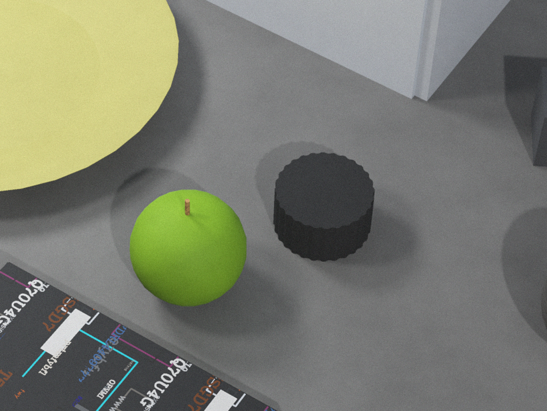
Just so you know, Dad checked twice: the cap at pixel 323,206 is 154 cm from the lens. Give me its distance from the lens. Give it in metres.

1.54 m from the camera.

